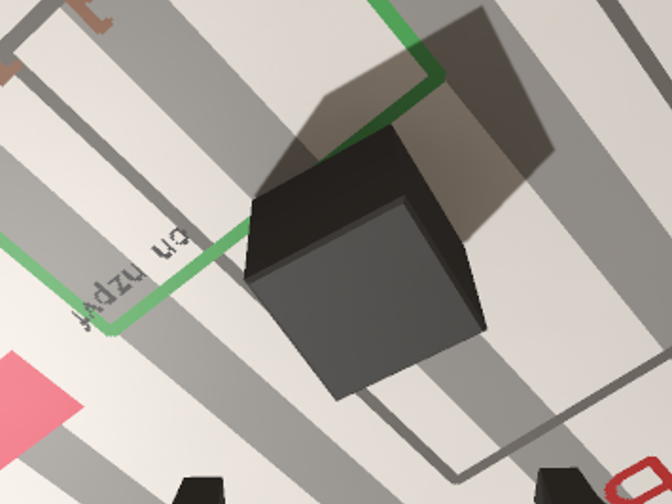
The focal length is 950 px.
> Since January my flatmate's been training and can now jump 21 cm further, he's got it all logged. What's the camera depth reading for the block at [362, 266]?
18.8 cm
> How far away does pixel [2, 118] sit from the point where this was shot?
20.9 cm
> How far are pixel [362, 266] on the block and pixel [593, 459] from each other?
11.6 cm
